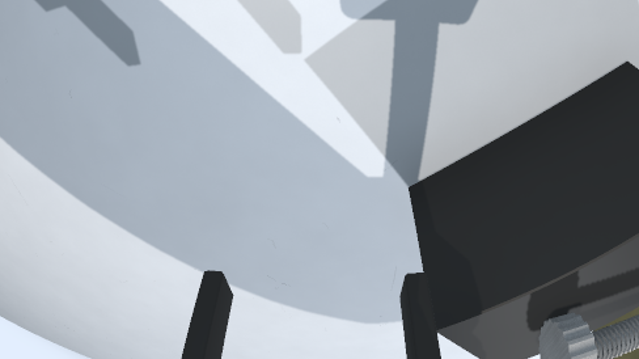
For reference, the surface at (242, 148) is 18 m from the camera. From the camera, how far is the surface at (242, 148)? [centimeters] That 18 m doesn't fit this picture. I'd estimate 17.5 cm.
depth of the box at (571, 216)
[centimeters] 10.8 cm
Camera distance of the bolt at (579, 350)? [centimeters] 9.5 cm
